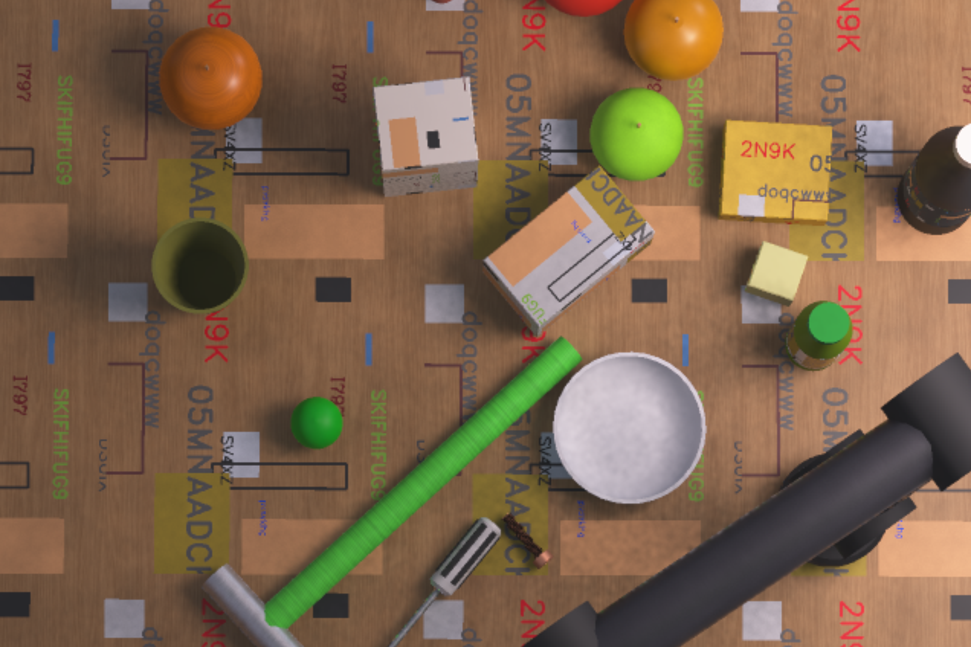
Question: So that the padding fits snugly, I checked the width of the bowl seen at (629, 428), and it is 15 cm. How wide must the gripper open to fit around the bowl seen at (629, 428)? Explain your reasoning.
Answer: Actual size ~ 15.0 cm (as stated)
No estimate is needed, so the answer is 15.0 cm.
